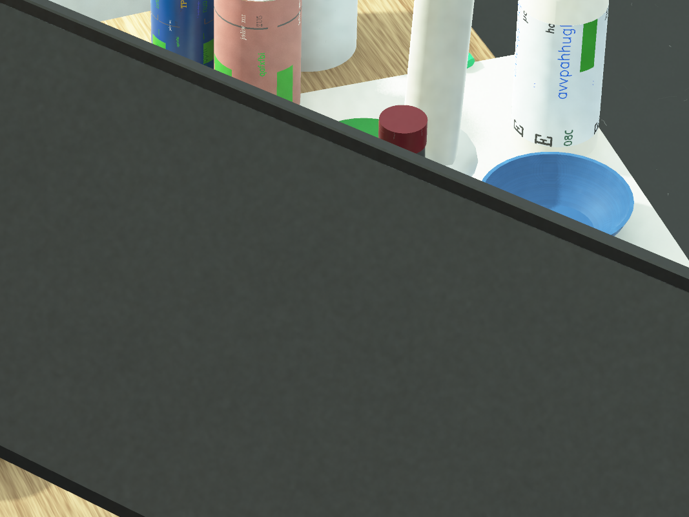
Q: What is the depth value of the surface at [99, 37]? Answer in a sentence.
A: It's 1.85 m away.
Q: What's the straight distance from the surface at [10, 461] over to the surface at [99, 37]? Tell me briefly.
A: Estimated: 0.36 m.
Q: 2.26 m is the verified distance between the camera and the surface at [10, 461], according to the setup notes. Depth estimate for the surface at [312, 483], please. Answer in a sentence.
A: The depth is 2.09 m.
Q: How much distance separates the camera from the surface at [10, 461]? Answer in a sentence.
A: That's 2.26 m.
